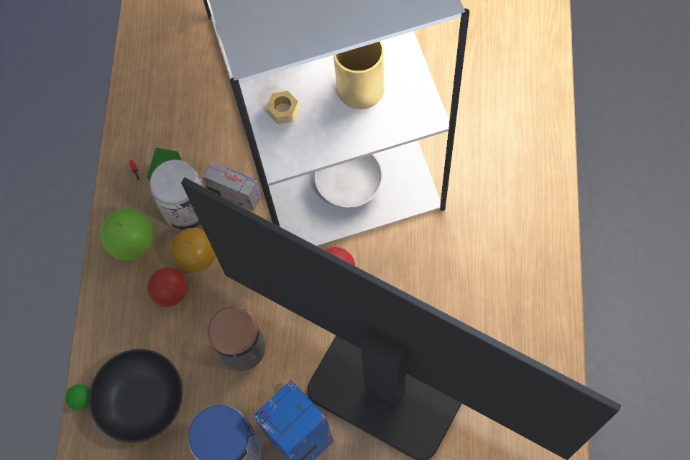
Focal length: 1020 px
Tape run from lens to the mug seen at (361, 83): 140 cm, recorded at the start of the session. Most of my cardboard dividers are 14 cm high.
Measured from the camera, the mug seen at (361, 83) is 140 cm away.
